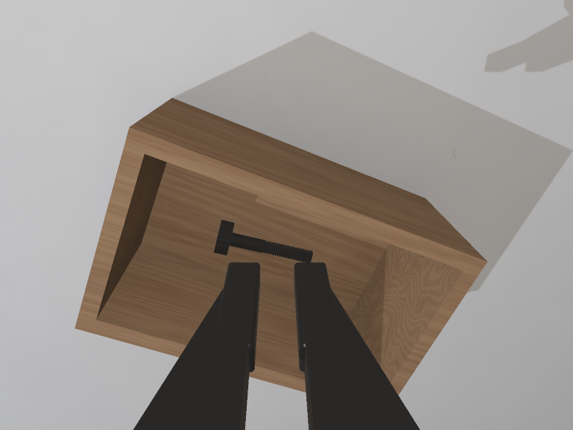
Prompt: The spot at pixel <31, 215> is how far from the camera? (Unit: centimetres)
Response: 24.3 cm, roughly.

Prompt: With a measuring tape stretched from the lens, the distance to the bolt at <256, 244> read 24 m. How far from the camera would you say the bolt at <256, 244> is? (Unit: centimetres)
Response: It looks closer to 23.9 cm, so I'd double-check that 24 m.

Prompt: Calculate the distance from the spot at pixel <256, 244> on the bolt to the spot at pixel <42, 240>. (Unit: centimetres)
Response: Approximately 12.8 cm.

